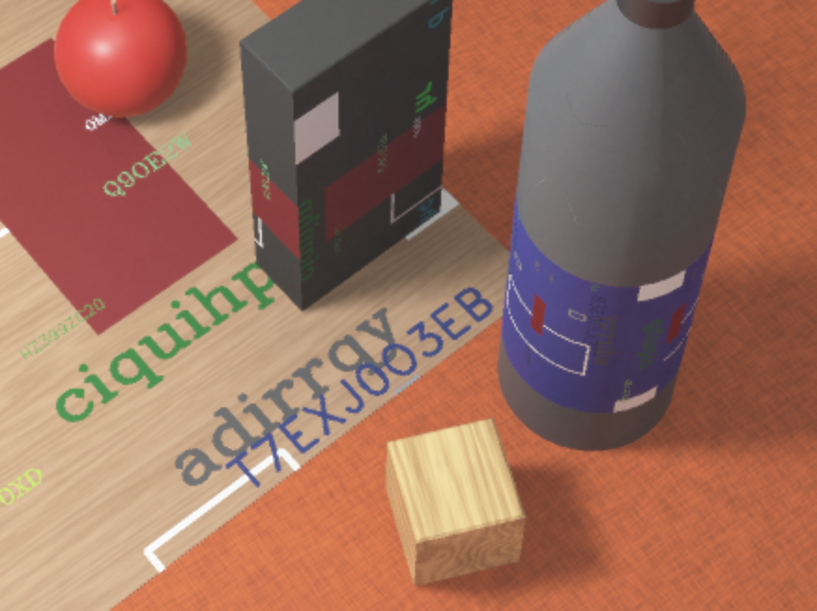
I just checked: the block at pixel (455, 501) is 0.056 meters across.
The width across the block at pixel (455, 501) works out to 0.056 meters.
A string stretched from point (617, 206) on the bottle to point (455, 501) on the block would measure 0.182 meters.
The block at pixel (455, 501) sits 0.913 meters from the camera.
